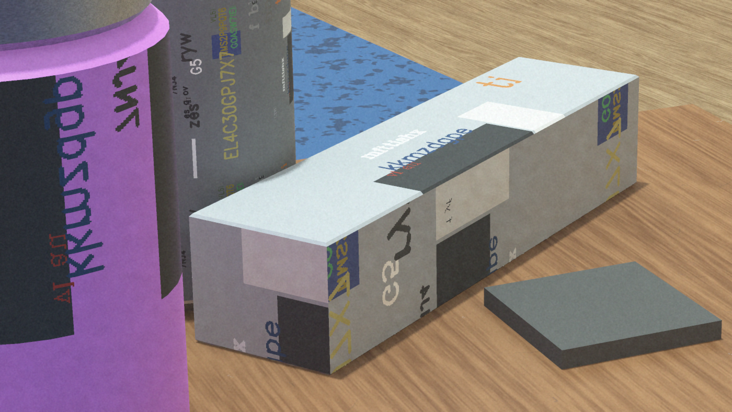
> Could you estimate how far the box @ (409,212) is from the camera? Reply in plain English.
I'd estimate 60.5 cm.
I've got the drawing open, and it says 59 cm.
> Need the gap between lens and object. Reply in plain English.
It's 59 cm, as stated.
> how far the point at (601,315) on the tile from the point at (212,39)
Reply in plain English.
13.3 cm
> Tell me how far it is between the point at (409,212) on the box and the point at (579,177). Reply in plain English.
It comes to 10.3 cm.
